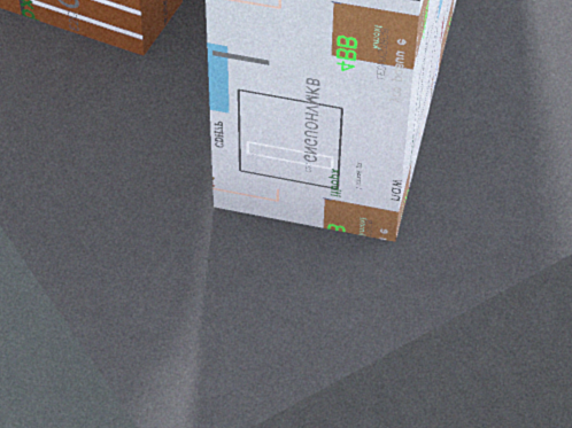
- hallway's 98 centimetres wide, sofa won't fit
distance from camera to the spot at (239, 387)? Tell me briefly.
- Depth: 43.8 centimetres.
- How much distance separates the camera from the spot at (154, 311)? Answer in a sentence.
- The camera is 45.4 centimetres from the spot at (154, 311).
